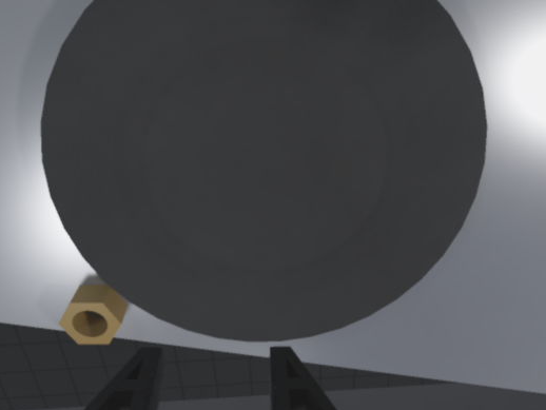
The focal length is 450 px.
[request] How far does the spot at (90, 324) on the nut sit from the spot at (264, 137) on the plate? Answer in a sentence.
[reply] The vector from the spot at (264, 137) on the plate to the spot at (90, 324) on the nut has a length of 6.4 inches.
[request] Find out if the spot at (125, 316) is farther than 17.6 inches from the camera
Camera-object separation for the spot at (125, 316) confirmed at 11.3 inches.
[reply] No.
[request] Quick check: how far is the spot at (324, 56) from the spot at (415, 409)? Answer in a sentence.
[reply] Between the spot at (324, 56) and the spot at (415, 409), the distance is 71.8 inches.
